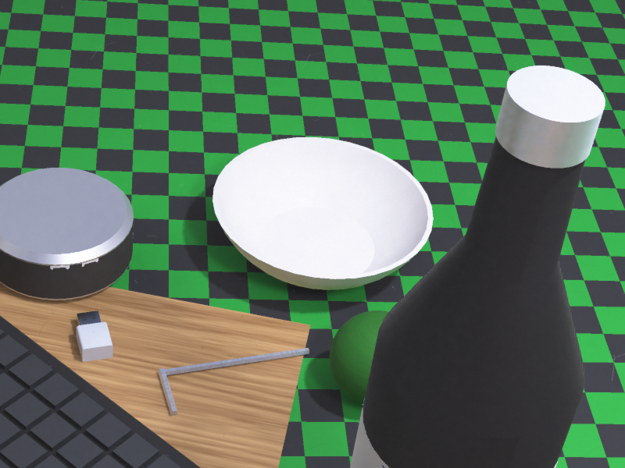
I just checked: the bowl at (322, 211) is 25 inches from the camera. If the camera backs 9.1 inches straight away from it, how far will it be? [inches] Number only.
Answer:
34.1
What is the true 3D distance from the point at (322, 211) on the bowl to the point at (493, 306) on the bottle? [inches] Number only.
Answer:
12.1
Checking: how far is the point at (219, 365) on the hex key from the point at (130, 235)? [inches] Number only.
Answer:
3
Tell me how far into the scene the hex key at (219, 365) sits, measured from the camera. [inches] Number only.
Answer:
21.6
